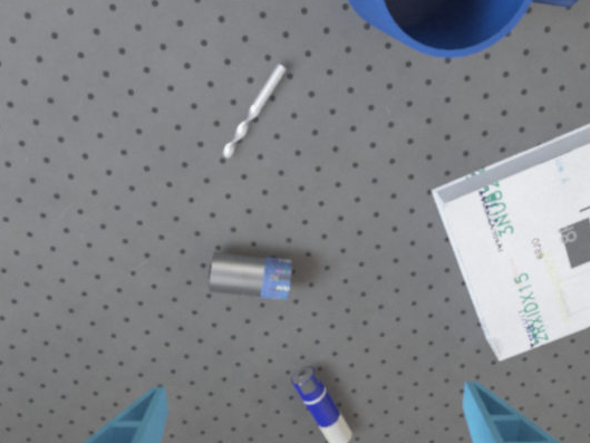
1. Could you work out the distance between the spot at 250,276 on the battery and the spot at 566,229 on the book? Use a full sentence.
Measured in 3D, the distance from the spot at 250,276 on the battery to the spot at 566,229 on the book is 197 millimetres.
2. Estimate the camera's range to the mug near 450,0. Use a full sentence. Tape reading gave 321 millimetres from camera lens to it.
Seen from the camera, the mug near 450,0 lies at a depth of 321 millimetres.
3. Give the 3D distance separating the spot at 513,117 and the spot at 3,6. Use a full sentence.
The spot at 513,117 and the spot at 3,6 are 297 millimetres apart.
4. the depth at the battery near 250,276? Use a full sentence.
Measured from the camera, the battery near 250,276 is 368 millimetres away.
